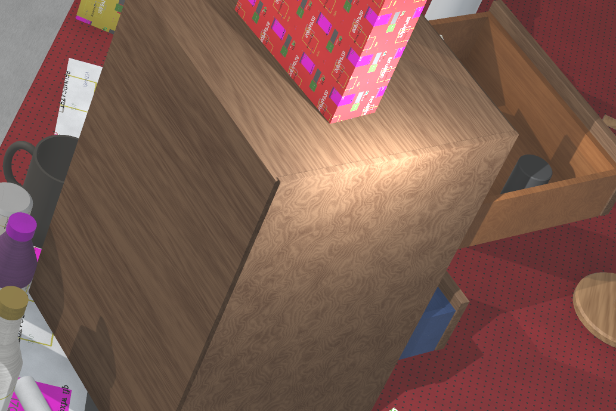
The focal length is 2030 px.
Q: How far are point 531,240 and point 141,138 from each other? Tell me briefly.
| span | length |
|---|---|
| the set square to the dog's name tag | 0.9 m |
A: Roughly 0.78 m.
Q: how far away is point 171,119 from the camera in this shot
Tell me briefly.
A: Looks like 1.99 m.
